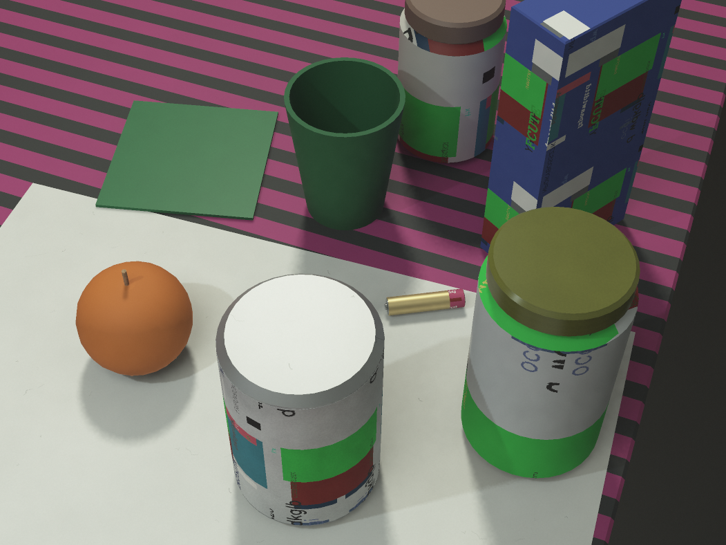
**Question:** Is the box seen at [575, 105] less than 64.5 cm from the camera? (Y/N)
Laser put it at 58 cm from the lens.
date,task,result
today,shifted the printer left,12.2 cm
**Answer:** Y

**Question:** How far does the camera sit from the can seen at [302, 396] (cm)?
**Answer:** 48.2 cm

